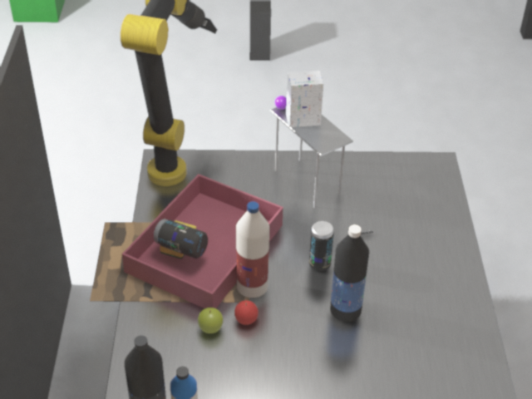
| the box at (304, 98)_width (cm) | 10 |
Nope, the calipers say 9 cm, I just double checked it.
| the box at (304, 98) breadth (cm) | 9 |
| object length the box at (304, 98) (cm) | 14 |
